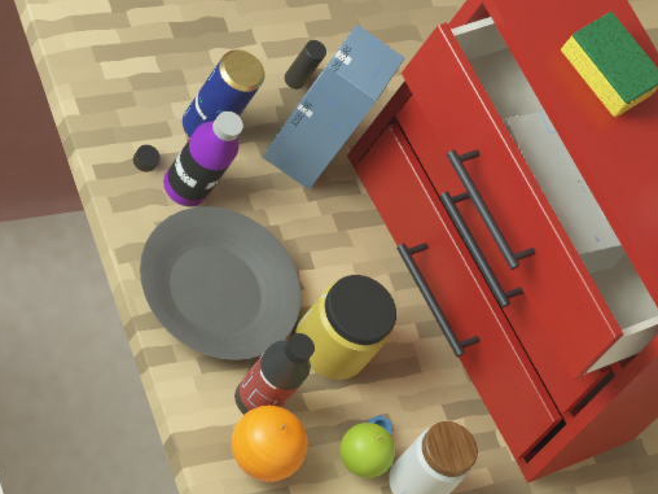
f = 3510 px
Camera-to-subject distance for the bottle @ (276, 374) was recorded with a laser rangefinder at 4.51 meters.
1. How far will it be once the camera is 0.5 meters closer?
That comes to 4.01 meters.
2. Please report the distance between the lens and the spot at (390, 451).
That's 4.59 meters.
